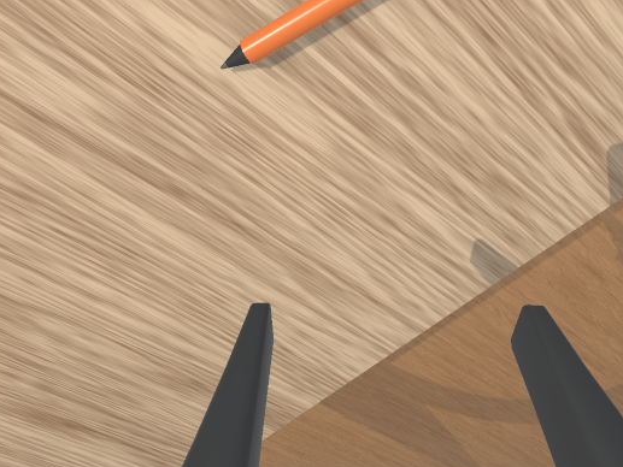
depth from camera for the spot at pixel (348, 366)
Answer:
324 mm
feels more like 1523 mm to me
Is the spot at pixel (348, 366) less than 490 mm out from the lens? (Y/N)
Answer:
Y
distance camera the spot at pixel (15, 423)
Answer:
378 mm
